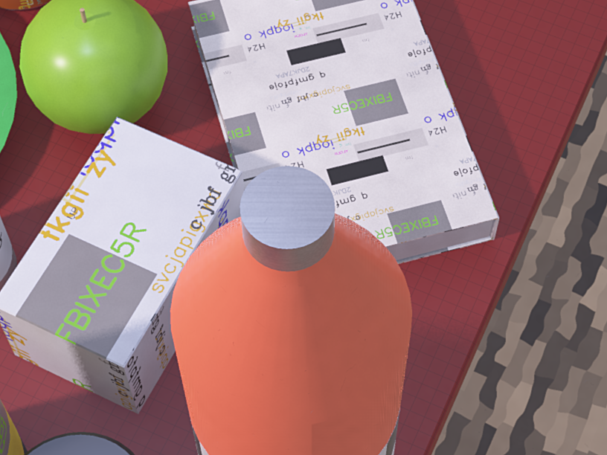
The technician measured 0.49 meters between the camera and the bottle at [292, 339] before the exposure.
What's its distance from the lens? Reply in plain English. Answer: Along the camera's viewing axis, the bottle at [292, 339] is 0.49 meters out.
